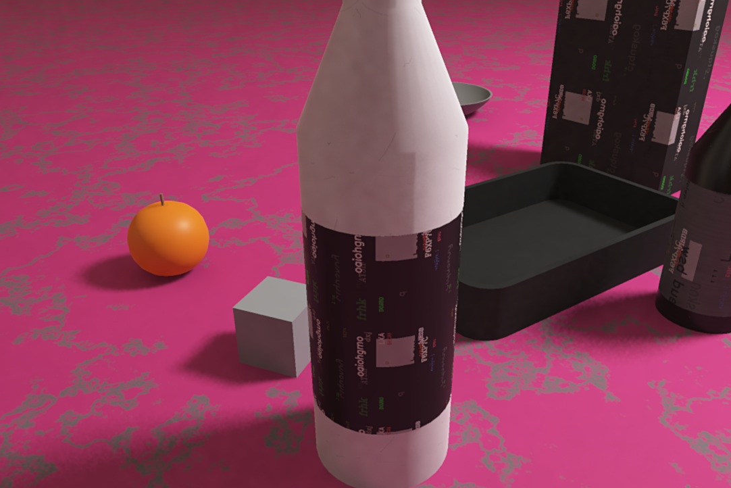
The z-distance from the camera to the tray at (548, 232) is 60 centimeters.
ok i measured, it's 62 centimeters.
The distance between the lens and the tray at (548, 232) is 62 centimeters.
